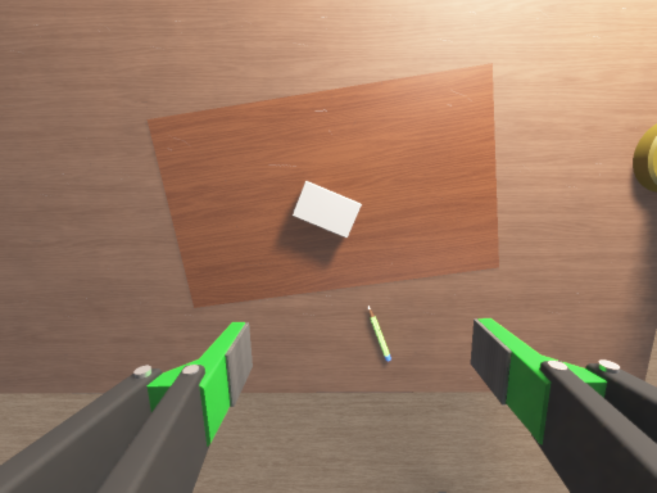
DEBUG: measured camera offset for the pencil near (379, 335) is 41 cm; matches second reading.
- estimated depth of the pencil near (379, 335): 41 cm
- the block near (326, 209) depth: 36 cm
